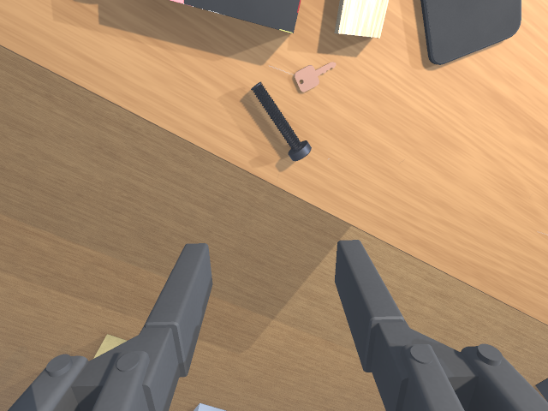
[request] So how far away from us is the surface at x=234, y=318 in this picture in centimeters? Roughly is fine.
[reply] Around 158 centimetres.
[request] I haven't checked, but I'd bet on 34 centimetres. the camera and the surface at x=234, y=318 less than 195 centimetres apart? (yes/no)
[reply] Yes.
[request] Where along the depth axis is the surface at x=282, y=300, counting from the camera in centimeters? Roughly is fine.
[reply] Around 152 centimetres.
